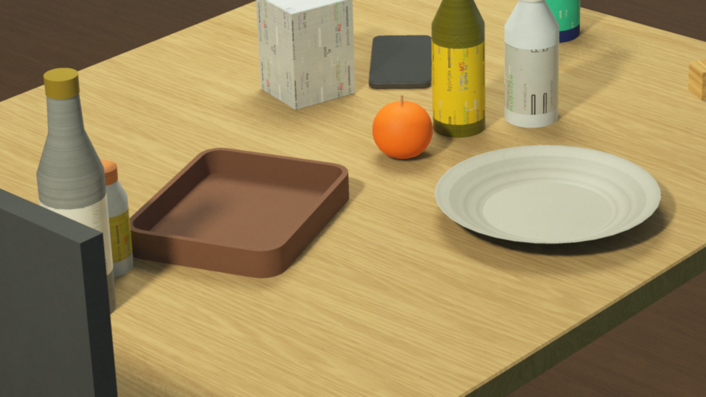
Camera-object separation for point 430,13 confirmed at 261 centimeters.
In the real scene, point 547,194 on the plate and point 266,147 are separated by 32 centimeters, point to point.
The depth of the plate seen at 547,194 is 214 centimeters.
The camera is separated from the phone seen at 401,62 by 245 centimeters.
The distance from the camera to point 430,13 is 261 centimeters.
